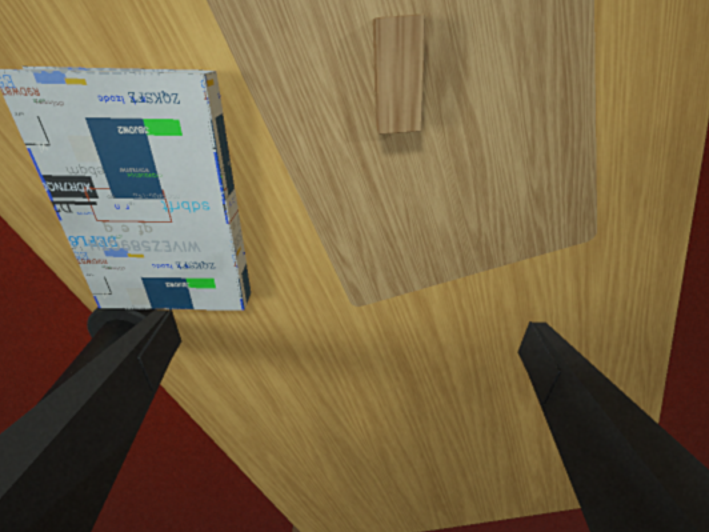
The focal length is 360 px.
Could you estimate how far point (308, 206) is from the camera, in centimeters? 37
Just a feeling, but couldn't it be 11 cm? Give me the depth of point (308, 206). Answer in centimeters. 37
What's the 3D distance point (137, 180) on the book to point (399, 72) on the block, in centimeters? 24.9
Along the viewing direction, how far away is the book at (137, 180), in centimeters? 32.1
